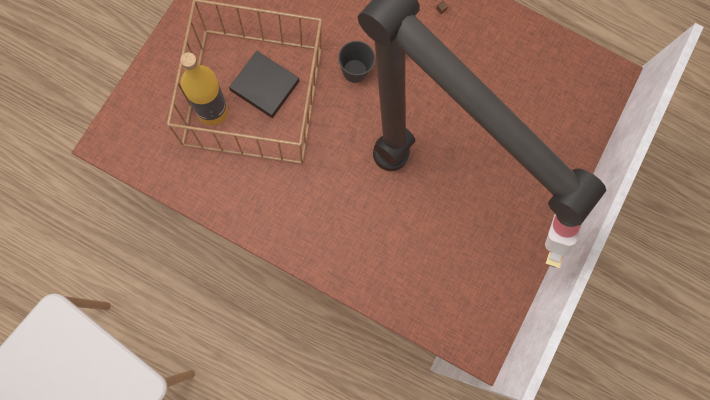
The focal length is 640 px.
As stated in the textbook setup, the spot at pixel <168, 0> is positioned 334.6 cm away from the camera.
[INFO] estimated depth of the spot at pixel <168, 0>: 334.6 cm
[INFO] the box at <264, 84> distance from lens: 209.4 cm
